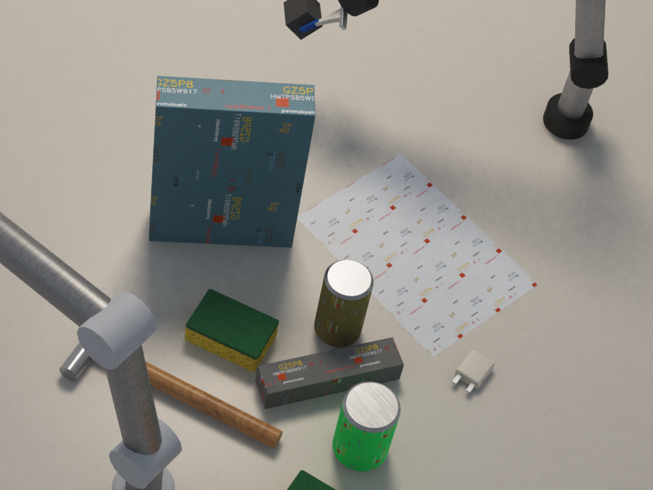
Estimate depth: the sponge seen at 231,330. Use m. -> 2.07 m.
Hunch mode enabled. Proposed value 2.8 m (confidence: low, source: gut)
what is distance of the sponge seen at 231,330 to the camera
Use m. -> 2.07 m.
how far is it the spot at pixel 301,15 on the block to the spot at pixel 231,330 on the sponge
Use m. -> 0.48 m.
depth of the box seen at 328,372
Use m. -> 2.04 m.
